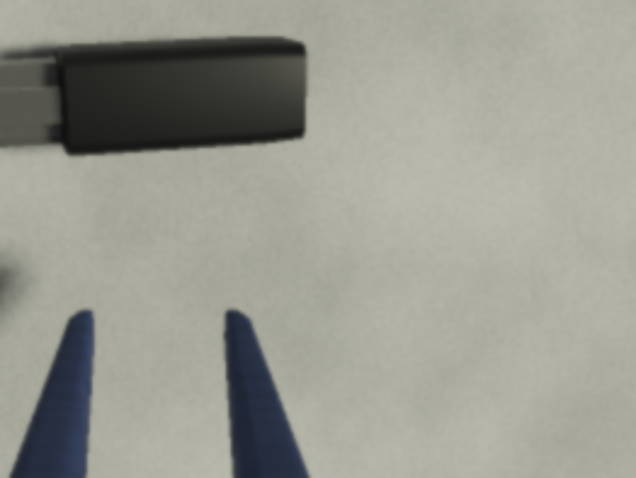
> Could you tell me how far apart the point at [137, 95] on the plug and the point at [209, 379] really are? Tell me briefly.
I'd say 5.6 cm.
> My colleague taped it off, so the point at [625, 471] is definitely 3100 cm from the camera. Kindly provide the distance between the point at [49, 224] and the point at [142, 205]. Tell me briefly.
About 1.5 cm apart.
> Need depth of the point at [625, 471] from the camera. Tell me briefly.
I think there's been a mix-up: it looks like 19.5 cm, not 3100 cm.
